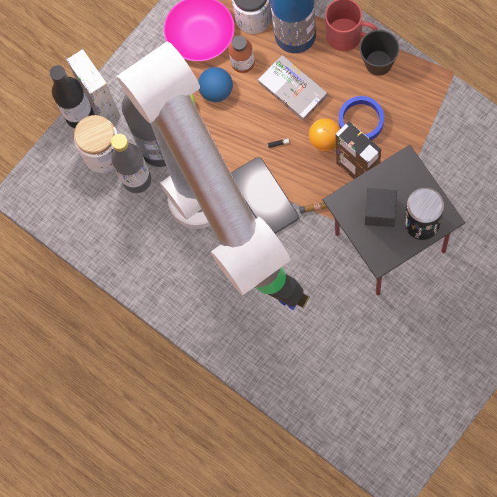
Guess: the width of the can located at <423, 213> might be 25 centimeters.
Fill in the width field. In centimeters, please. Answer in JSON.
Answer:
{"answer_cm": 6}
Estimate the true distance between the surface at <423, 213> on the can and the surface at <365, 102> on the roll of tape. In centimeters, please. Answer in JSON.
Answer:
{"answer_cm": 48}
